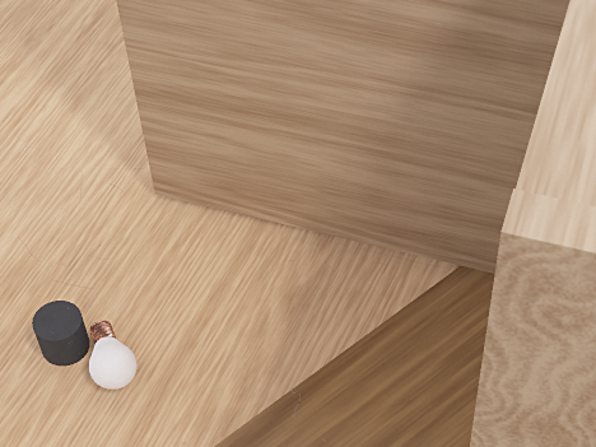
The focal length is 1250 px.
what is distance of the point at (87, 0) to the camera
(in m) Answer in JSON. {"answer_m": 1.006}
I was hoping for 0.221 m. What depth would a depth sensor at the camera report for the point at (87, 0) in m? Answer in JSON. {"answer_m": 1.006}
